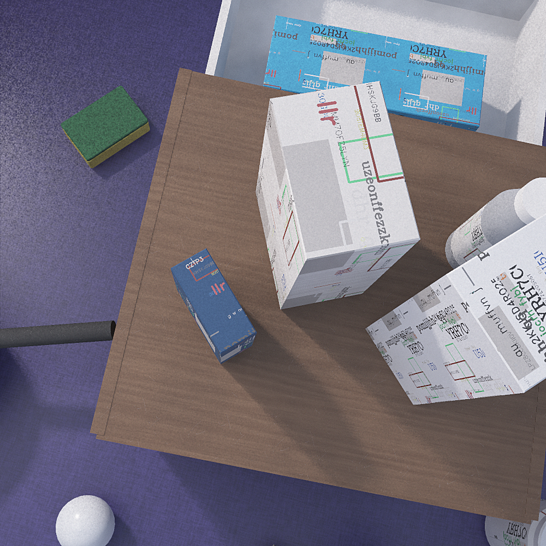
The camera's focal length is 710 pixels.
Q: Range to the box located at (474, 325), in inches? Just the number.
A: 14
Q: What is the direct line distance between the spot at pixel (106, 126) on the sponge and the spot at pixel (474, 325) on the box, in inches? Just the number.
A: 27
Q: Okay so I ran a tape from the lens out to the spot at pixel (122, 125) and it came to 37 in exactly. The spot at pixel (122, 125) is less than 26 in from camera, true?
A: no
